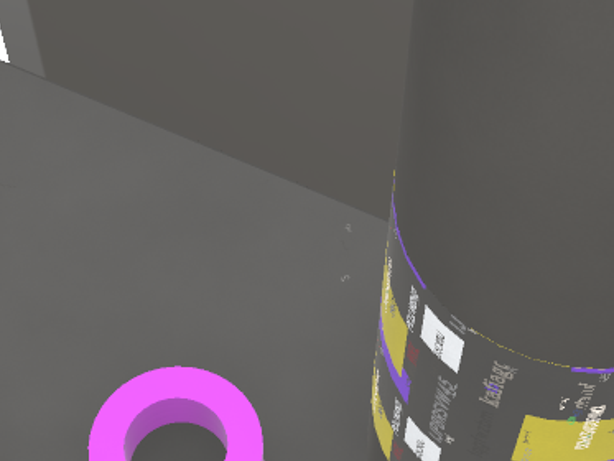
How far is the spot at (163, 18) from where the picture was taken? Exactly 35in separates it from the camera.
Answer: 35in
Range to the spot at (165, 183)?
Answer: 21.3in
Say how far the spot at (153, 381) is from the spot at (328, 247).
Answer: 3.3in
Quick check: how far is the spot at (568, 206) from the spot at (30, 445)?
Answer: 10.2in
